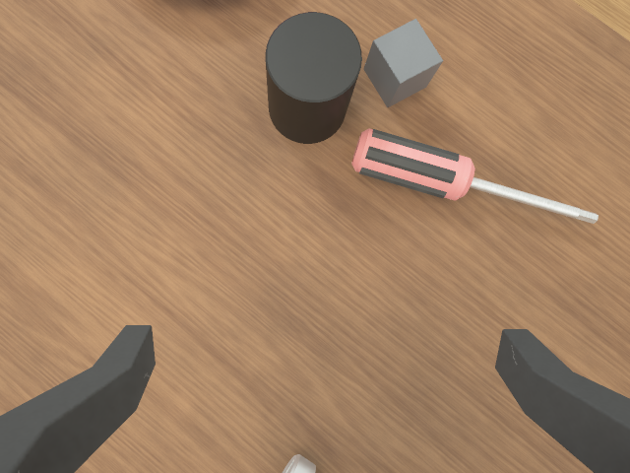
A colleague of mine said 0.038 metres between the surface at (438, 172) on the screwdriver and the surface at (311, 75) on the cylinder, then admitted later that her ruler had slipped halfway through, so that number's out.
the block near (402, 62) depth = 0.249 metres
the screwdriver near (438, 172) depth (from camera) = 0.247 metres
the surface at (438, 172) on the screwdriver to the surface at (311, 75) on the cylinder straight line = 0.08 metres
